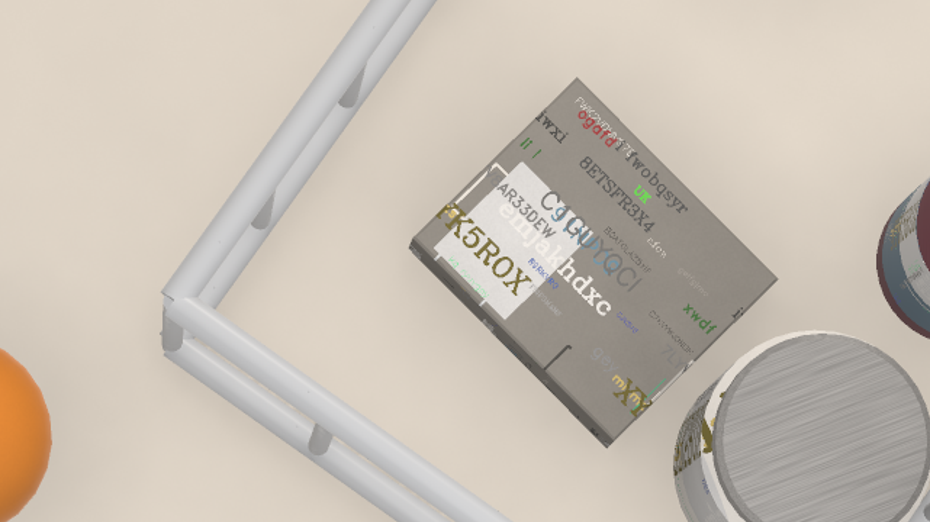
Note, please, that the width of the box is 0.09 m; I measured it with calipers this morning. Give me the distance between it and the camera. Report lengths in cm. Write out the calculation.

Physical size = 9.0 cm (your figure)
Endpoints: (492, 161), (692, 363)
Size in the image = √((692 − 492)² + (363 − 161)²) = 284 px
Focal length ≈ 5760 px
Distance from the camera = focal length × physical size ÷ size in the image = 5760 × 9.0 ÷ 284 = 182.5 cm
